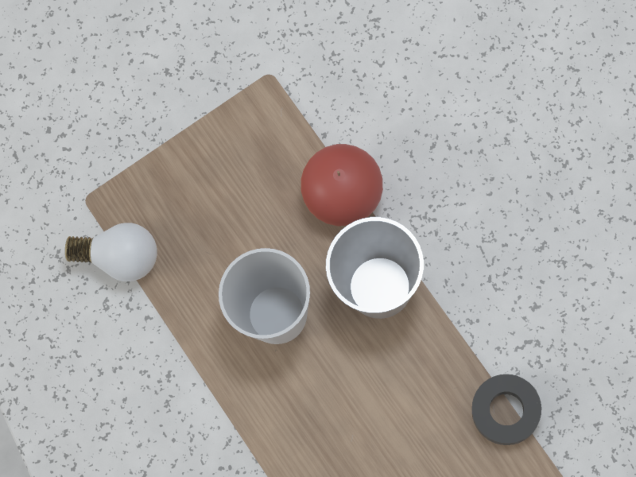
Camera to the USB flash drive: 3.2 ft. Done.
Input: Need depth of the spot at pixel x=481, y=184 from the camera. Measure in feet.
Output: 5.1 ft
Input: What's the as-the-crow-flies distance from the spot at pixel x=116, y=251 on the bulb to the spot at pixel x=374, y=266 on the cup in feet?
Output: 0.8 ft
